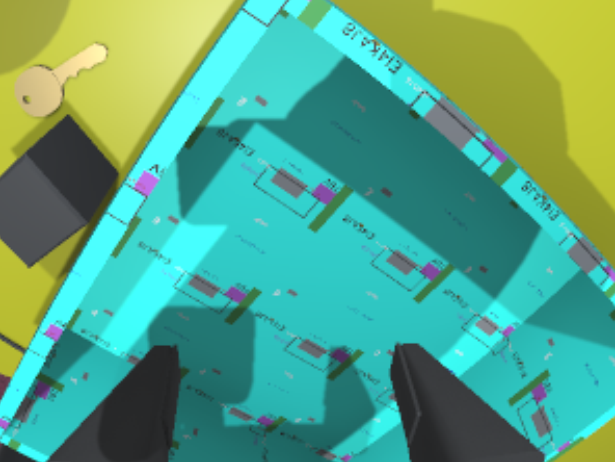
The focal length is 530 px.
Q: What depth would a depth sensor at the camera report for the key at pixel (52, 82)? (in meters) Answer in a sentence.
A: Along the camera's viewing axis, the key at pixel (52, 82) is 0.206 m out.
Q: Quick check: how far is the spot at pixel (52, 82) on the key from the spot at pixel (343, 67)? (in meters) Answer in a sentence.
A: Measured point to point, the spot at pixel (52, 82) on the key and the spot at pixel (343, 67) are 0.124 m apart.
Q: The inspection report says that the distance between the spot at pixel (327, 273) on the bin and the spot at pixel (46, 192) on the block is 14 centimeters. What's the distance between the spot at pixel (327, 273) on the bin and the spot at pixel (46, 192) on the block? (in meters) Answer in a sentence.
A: Taking depth into account, the spot at pixel (327, 273) on the bin and the spot at pixel (46, 192) on the block are 0.14 m apart.
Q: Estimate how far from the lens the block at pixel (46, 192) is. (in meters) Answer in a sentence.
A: The block at pixel (46, 192) sits 0.183 m from the camera.
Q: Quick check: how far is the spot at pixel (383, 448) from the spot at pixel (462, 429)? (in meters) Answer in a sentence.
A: As the crow flies, the spot at pixel (383, 448) to the spot at pixel (462, 429) is 0.23 m.
